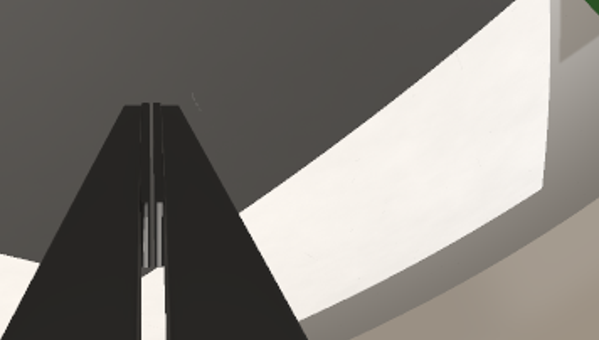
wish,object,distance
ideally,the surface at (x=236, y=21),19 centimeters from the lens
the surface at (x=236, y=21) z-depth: 26.2 centimeters
